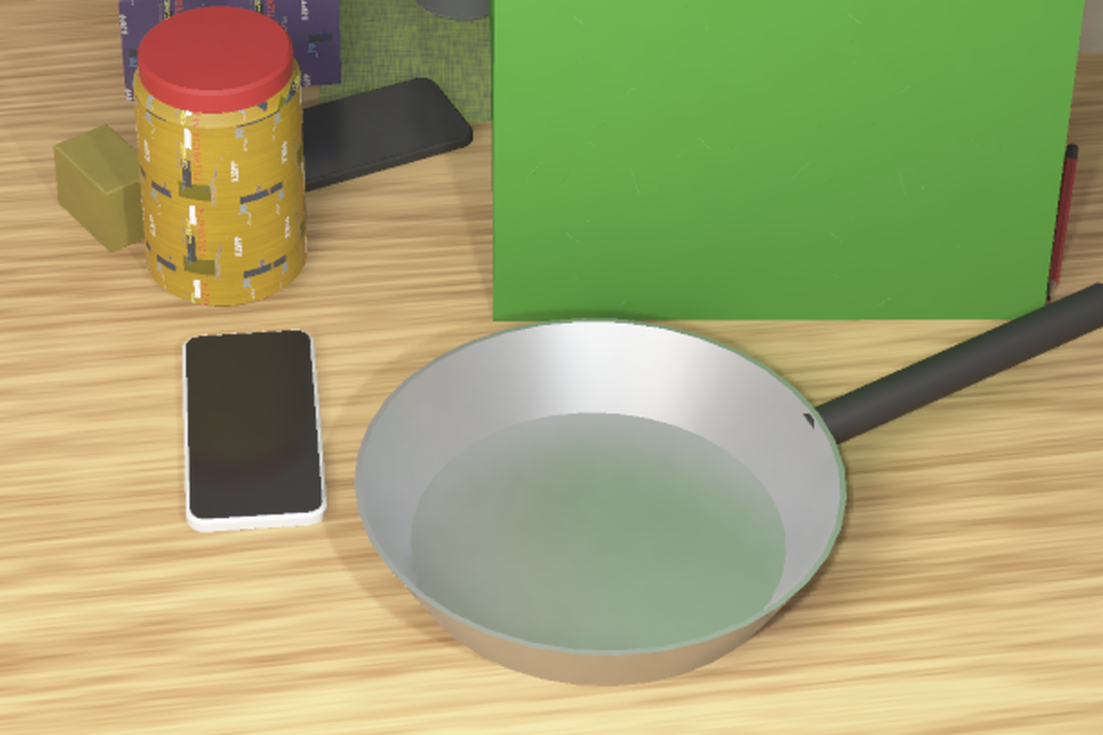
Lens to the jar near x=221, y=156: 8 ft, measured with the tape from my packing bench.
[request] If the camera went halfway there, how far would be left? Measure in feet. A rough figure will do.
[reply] 4 ft
